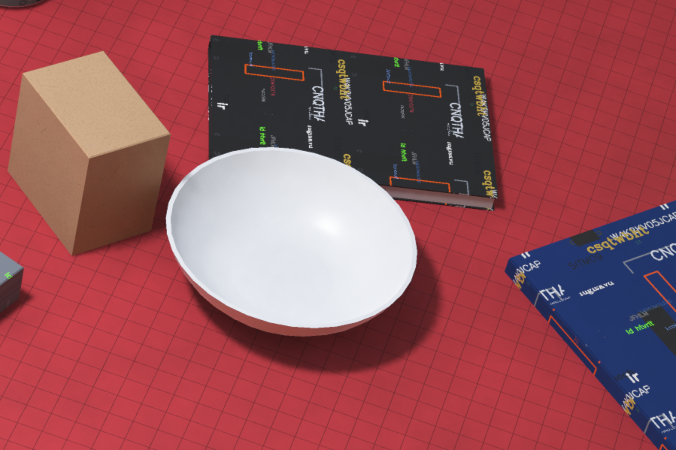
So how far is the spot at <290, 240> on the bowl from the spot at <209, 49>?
Straight line: 0.2 m.
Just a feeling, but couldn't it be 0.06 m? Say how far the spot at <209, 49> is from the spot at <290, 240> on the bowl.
Approximately 0.2 m.
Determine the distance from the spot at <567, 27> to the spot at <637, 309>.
My estimate is 0.31 m.
